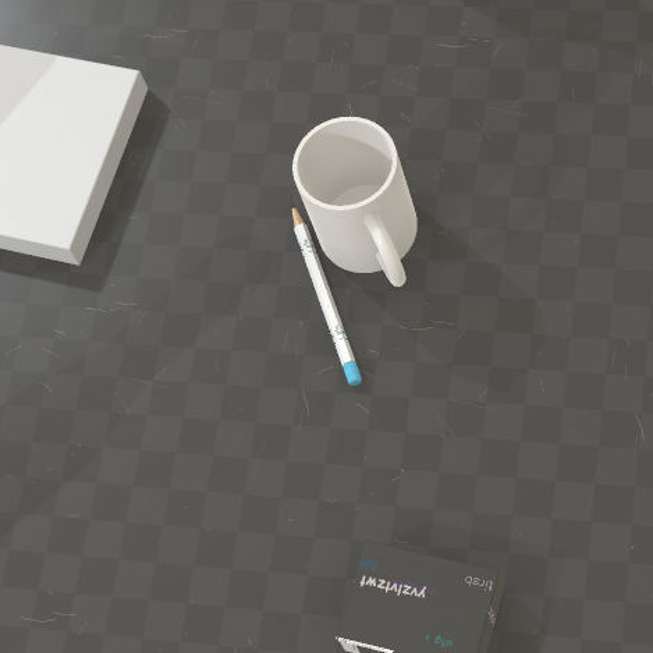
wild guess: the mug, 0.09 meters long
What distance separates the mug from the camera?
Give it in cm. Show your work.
True size: about 10.7 cm
Opposite edges: (331, 121), (378, 271)
Apparent size = sqrt((378 - 331)^2 + (271 - 121)^2) = 157 px
Focal length: about 2180 px
Distance = focal length * true size / apparent size = 2180 * 10.7 / 157 = 148.6 cm
